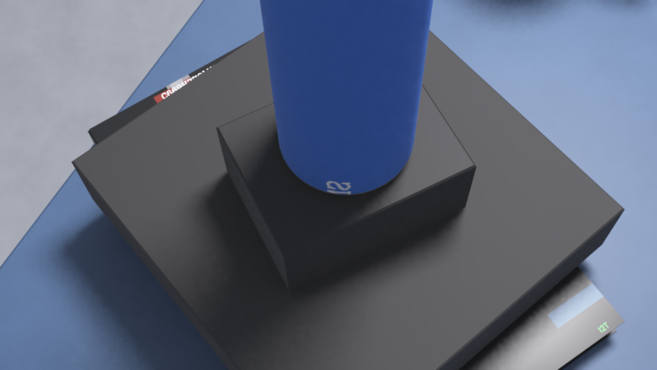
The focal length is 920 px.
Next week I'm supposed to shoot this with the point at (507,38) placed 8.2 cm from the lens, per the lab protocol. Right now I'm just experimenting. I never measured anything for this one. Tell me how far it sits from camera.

49.6 cm.

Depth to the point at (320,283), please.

37.7 cm.

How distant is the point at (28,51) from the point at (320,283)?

107.8 cm.

